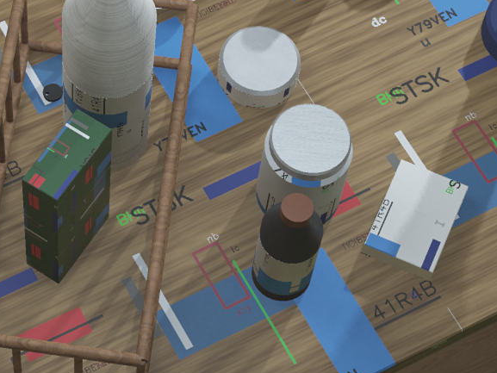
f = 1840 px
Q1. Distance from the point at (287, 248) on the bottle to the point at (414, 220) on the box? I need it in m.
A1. Roughly 0.18 m.

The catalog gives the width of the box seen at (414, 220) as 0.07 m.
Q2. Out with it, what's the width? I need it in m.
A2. 0.07 m wide.

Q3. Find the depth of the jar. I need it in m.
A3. The depth is 1.75 m.

